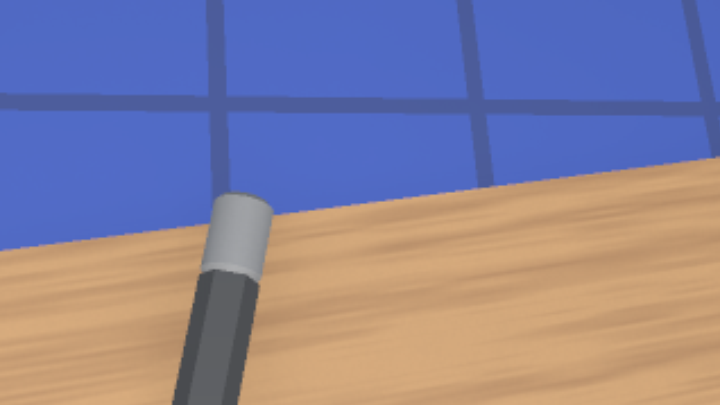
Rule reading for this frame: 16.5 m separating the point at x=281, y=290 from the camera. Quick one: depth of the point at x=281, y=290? That 16.5 m doesn't fit this picture. I'd estimate 16.5 cm.
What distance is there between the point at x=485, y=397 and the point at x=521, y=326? I'd say 1.4 cm.
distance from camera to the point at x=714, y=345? The point at x=714, y=345 sits about 17.3 cm away.
